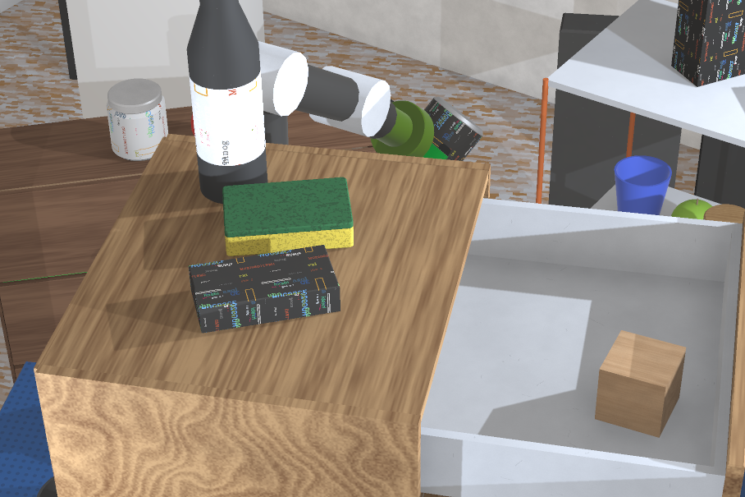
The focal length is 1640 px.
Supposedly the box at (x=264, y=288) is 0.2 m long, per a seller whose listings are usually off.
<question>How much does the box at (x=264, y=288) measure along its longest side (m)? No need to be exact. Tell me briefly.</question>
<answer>I'd put the box at (x=264, y=288) at 0.1 m.</answer>
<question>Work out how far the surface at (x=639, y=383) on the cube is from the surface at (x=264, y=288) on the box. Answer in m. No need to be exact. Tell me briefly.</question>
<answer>Straight line: 0.3 m.</answer>
